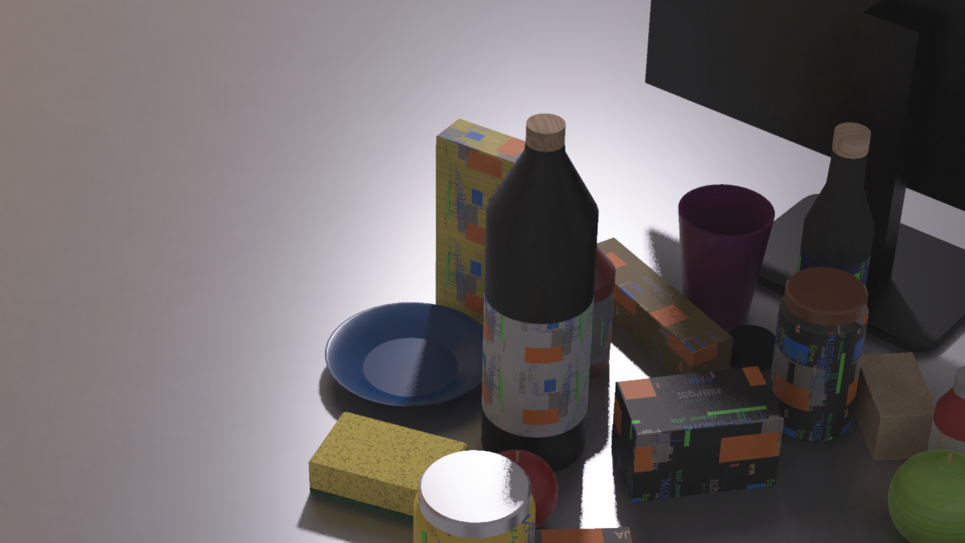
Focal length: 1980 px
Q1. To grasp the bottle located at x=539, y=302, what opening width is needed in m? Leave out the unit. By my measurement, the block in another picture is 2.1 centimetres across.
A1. 0.09

